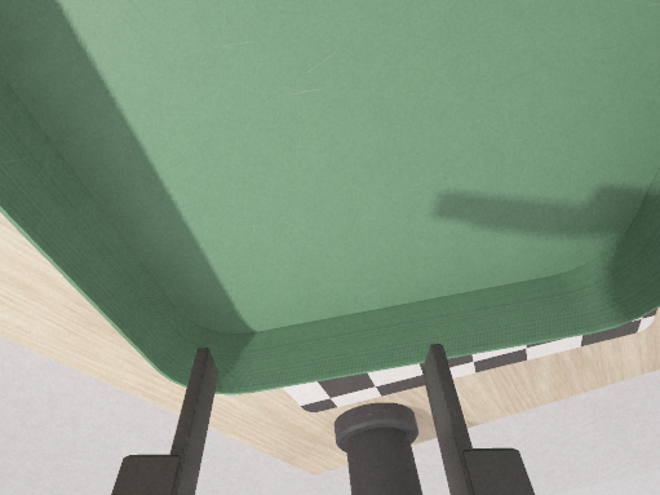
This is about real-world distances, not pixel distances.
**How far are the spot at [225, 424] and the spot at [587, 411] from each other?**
That's roughly 267.6 centimeters.

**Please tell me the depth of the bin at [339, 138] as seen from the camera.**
18.7 centimeters from the camera.

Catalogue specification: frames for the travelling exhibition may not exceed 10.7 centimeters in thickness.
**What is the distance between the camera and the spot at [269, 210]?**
Roughly 21 centimeters from the viewpoint.

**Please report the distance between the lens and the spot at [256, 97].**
Maybe 17 centimeters.

